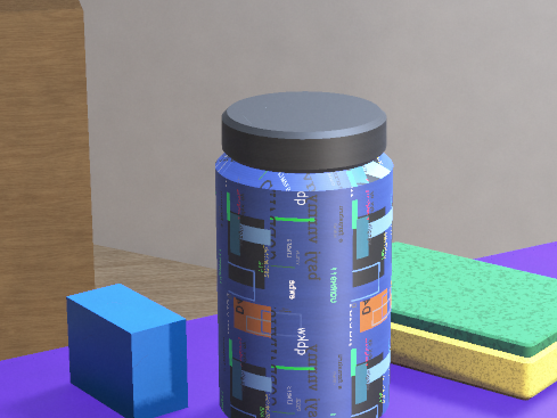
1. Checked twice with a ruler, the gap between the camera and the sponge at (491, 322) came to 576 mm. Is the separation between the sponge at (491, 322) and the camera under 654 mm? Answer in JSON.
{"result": true}
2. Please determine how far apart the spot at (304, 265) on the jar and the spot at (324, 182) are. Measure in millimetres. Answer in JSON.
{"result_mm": 25}
